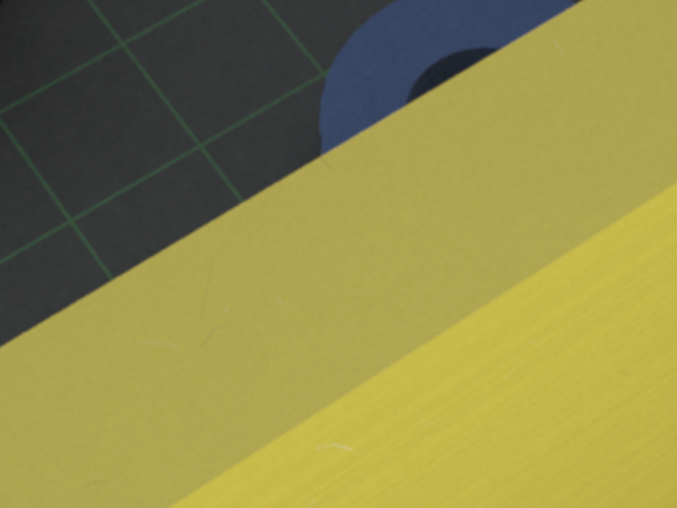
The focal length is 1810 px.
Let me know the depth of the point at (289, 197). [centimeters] 15.7
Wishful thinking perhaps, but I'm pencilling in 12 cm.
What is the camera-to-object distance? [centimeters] 15.7
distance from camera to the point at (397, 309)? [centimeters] 15.2
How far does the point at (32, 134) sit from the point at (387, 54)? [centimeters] 7.5
